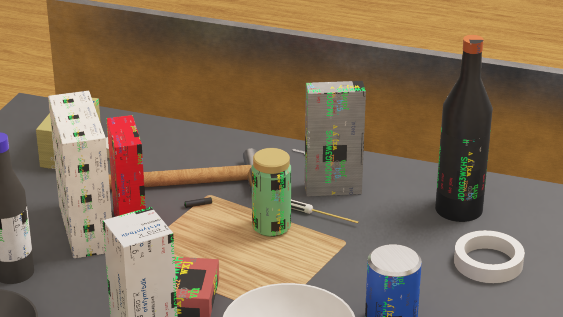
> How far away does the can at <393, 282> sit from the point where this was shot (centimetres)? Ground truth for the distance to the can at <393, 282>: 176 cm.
176
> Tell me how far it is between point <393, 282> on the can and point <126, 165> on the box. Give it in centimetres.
45
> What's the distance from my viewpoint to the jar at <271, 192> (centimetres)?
197
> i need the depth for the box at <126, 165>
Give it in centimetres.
194
